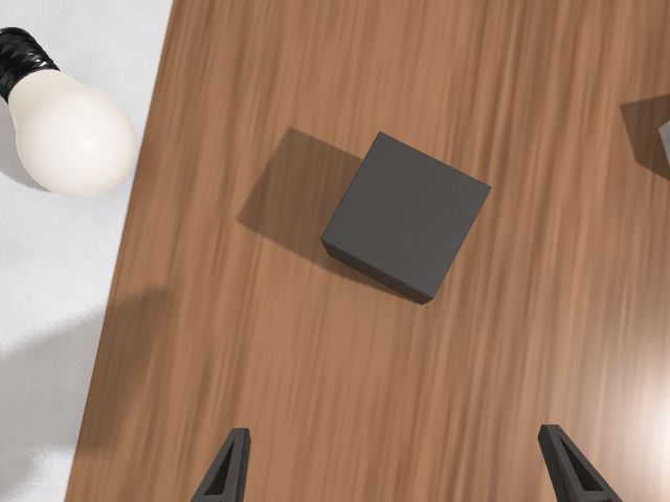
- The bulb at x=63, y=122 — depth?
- The bulb at x=63, y=122 is at a depth of 21.9 cm.
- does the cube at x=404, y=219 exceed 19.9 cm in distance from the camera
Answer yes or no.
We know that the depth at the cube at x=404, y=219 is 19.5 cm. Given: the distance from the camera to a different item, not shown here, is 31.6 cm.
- no
